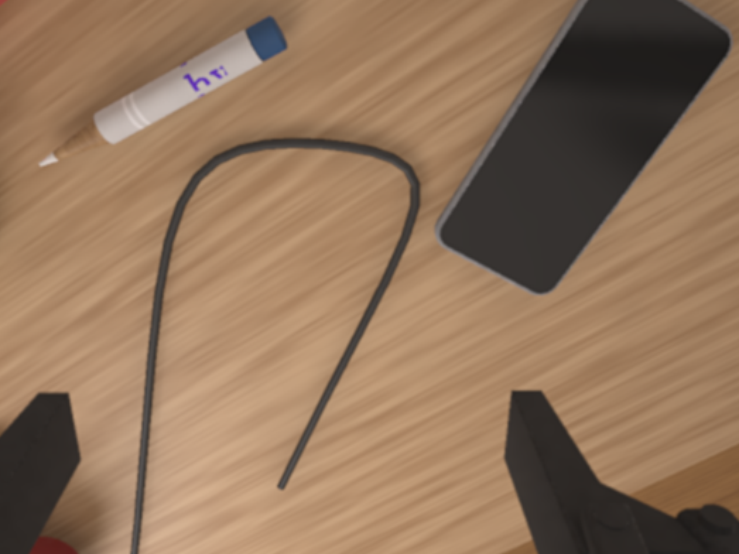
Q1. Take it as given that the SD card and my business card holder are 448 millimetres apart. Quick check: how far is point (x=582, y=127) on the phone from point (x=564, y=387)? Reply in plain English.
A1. The direct distance between point (x=582, y=127) on the phone and point (x=564, y=387) works out to 153 millimetres.

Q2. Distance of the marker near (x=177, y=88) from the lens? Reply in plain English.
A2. The marker near (x=177, y=88) is at a depth of 293 millimetres.

